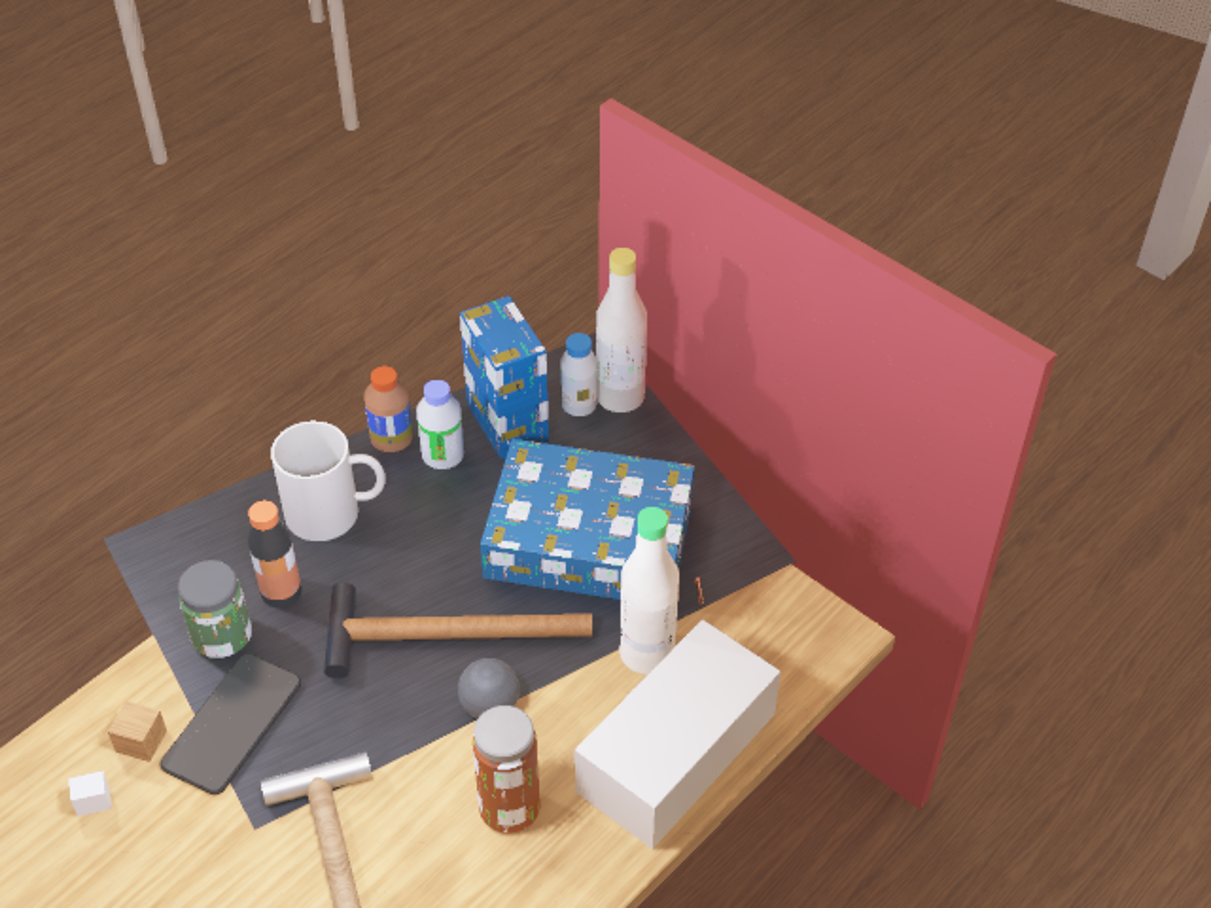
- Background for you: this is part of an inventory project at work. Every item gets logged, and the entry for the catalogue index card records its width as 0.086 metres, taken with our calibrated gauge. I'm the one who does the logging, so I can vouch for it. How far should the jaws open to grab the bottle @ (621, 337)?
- Approximately 0.06 metres
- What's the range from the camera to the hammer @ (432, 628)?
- Approximately 1.87 metres
